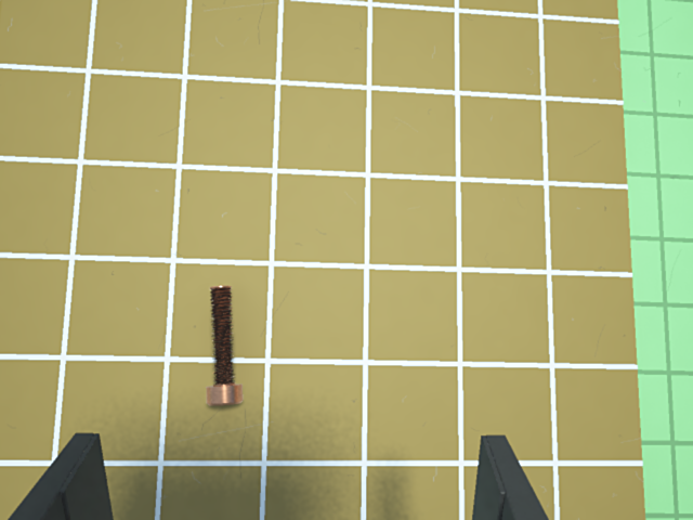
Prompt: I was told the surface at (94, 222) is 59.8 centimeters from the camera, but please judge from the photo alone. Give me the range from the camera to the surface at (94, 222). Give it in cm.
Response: 21.9

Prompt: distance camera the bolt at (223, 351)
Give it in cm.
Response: 20.7

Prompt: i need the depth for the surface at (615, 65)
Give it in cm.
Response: 24.8

